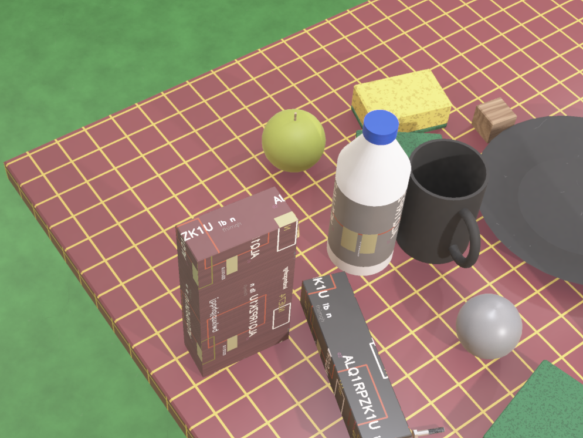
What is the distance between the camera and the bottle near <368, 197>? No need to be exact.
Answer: About 34 in
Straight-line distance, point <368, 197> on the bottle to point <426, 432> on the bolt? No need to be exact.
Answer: About 8 in
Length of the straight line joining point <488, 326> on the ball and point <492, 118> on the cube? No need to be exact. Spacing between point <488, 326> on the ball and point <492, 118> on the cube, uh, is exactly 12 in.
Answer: 12 in
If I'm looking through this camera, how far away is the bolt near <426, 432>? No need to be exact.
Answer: About 36 in
